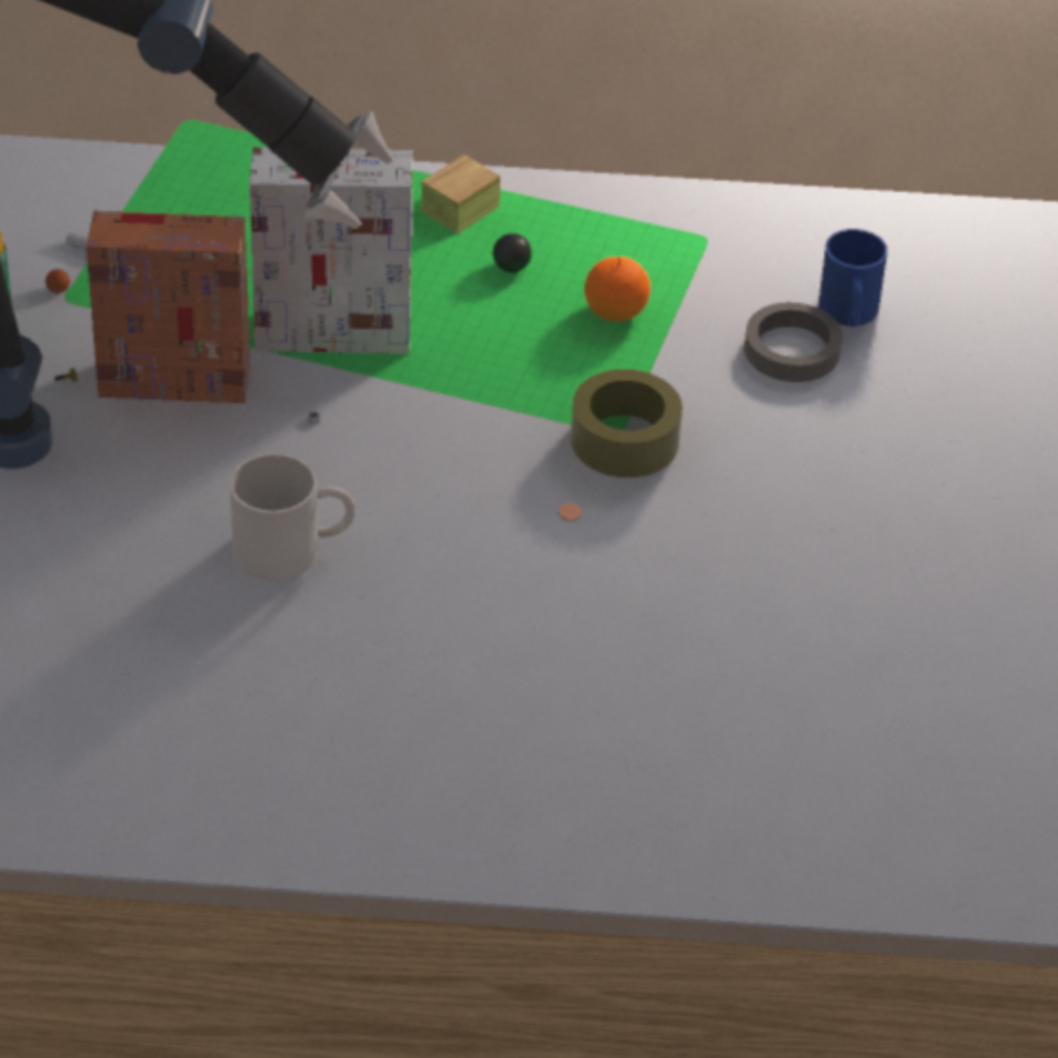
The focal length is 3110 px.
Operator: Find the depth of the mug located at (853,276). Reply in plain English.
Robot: Maybe 3.25 m.
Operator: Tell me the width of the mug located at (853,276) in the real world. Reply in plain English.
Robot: Roughly 0.06 m.
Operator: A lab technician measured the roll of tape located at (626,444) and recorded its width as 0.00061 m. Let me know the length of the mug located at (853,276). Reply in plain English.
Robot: Around 0.1 m, longest side.
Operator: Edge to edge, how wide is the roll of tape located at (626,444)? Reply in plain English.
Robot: About 0.11 m, going by the photo. Is 0.00061 m a typo?
